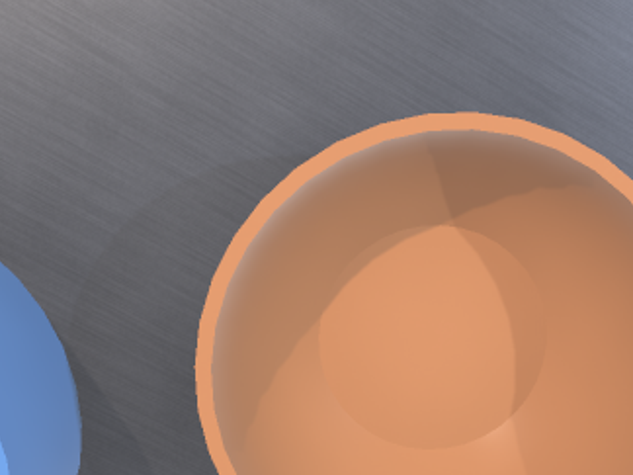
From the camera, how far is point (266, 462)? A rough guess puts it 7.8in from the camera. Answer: 7.3in
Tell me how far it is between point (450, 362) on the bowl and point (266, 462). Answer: 1.9in
